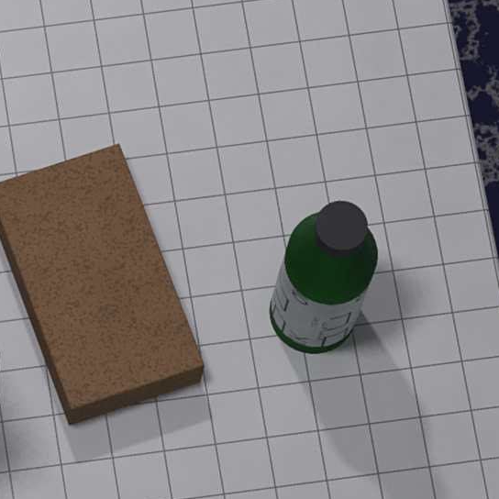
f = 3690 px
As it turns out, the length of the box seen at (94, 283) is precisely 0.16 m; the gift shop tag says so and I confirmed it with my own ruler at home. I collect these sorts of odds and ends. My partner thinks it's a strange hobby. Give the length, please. 0.16 m.
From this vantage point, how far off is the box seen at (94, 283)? The depth is 2.3 m.
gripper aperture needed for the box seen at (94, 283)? 0.09 m wide.
